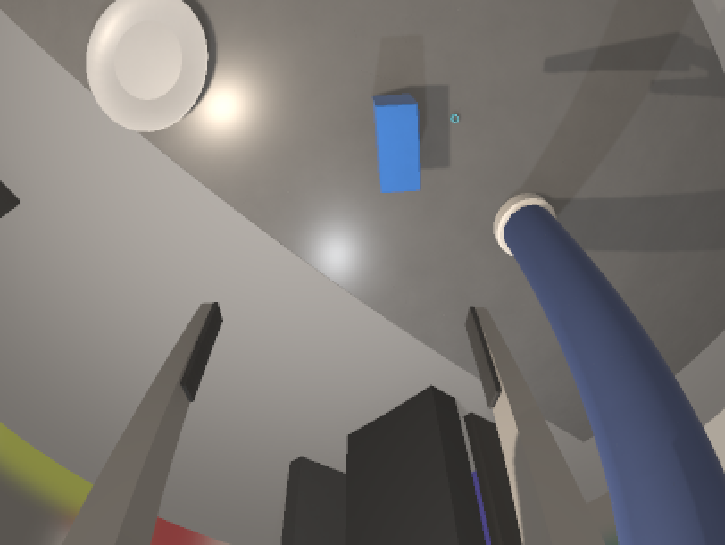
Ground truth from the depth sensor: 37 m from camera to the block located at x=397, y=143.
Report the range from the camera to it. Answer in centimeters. It looks closer to 37.1 cm, so I'd double-check that 37 m.
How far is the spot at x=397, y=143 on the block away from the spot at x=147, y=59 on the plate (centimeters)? 32 cm
